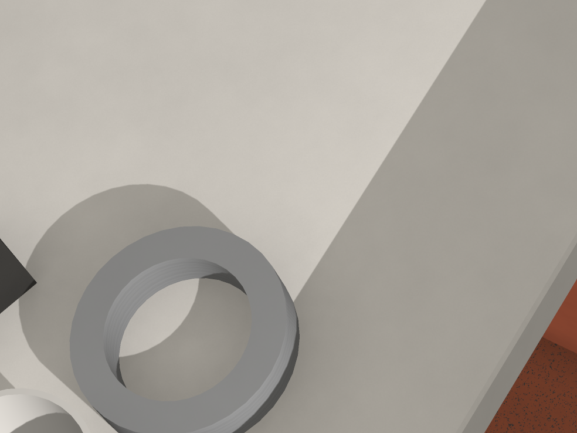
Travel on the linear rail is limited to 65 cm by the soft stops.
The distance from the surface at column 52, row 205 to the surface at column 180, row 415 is 16 cm.
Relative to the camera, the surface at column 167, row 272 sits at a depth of 113 cm.
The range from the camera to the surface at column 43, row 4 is 124 cm.
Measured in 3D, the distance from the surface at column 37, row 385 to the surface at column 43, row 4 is 23 cm.
